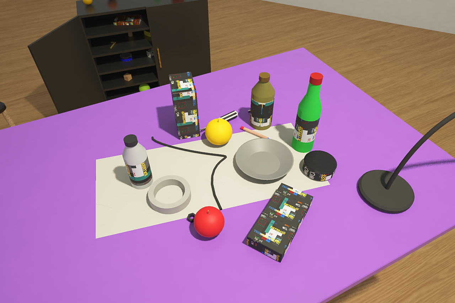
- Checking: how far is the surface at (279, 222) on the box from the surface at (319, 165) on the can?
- 208 millimeters
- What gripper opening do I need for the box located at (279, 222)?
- 85 millimeters
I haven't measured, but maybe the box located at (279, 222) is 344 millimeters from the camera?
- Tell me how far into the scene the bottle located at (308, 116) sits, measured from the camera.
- 851 millimeters
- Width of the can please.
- 83 millimeters
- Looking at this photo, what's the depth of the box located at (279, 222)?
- 742 millimeters
